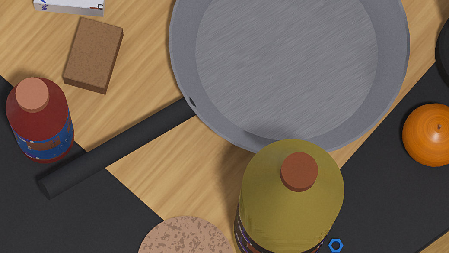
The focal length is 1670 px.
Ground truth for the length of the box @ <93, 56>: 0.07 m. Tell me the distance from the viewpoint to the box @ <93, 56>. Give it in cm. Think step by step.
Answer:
True size: about 7.0 cm (given)
Endpoints: (83, 88), (103, 23)
Size in the image = sqrt((103 - 83)^2 + (88 - 23)^2) = 68 px
Distance from the camera = focal length * true size / size in the image = 1670 * 7.0 / 68 = 171.9 cm
